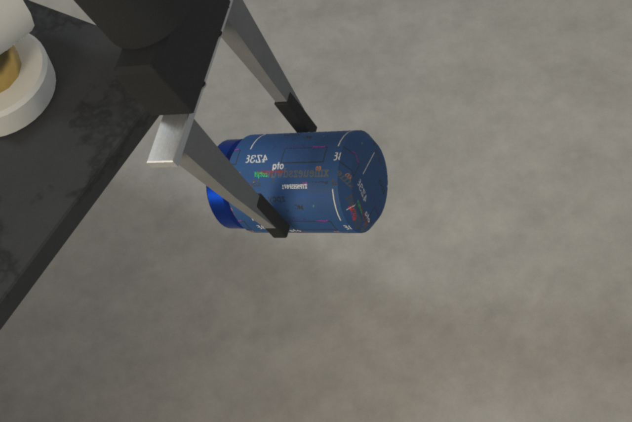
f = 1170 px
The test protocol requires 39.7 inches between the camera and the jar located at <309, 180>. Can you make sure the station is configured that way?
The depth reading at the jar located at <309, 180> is 27.8 inches.
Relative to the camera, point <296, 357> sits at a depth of 69.3 inches.
